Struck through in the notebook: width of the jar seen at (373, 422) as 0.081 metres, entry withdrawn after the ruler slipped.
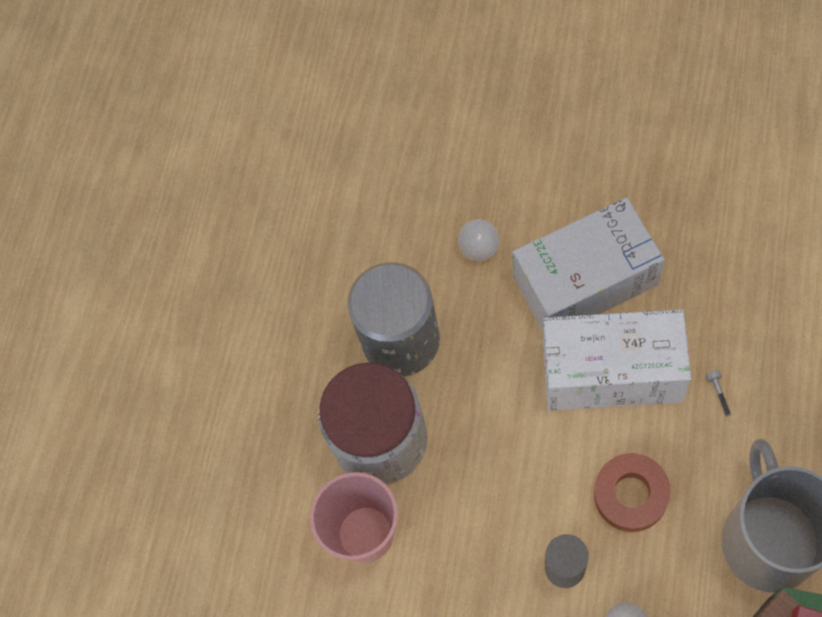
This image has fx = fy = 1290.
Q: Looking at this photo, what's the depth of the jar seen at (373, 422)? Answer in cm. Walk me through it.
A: True size ≈ 8.5 cm
Endpoints: (330, 449), (417, 398)
Size in pixels = √((417 - 330)² + (449 - 398)²) = 101 px
Distance from the camera = focal length × true size / size in pixels = 1290 × 8.5 / 101 = 108.6 cm
